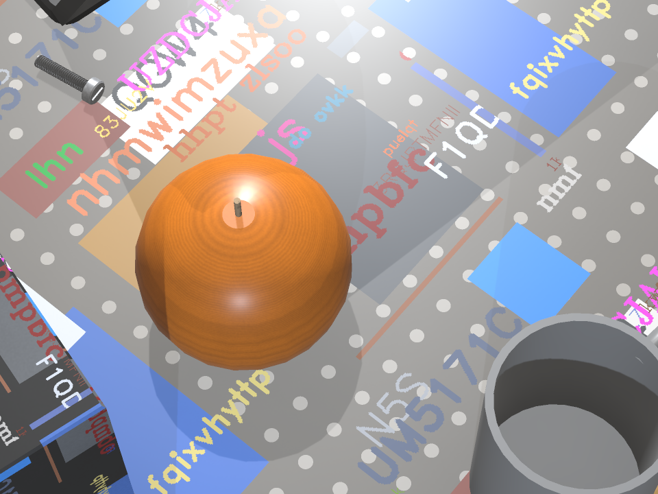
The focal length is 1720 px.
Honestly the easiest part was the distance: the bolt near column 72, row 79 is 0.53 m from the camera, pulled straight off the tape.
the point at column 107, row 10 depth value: 0.55 m
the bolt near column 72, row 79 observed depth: 0.53 m
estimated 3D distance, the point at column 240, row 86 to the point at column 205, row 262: 0.1 m
